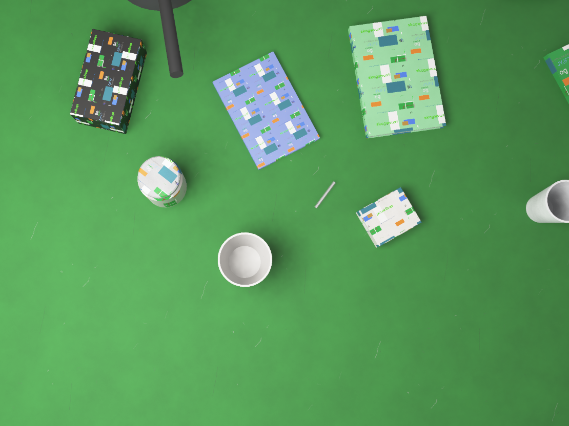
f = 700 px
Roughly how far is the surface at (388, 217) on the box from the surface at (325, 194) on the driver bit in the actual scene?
Just about 0.12 m.
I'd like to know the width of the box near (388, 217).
That'd be about 0.09 m.
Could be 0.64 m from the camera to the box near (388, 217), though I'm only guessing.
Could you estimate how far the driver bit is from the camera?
Estimated at 1.24 m.
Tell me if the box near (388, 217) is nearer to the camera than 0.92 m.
No
